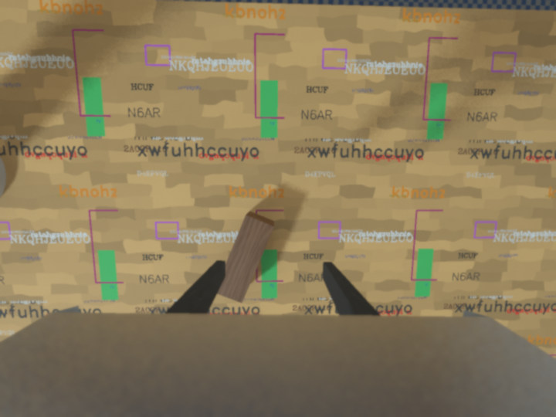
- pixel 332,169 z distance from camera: 24.2 cm
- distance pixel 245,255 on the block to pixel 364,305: 14.5 cm
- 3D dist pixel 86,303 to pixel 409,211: 40.3 cm
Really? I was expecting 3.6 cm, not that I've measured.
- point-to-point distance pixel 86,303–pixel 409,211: 40.3 cm
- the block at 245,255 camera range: 21.4 cm
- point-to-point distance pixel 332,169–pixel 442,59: 17 cm
